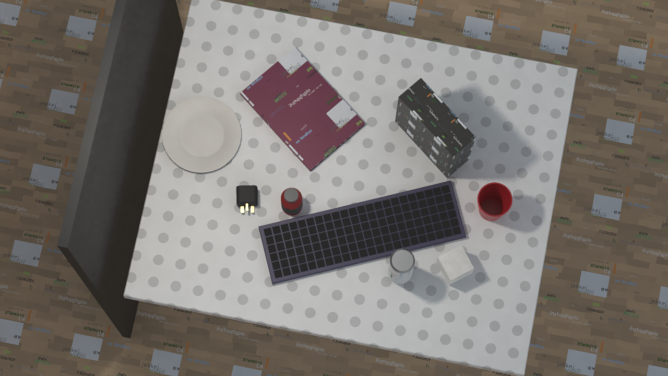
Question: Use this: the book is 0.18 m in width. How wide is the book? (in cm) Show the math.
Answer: Actual size ≈ 18.0 cm, as given
There's nothing to calculate: the width is 18.0 cm.
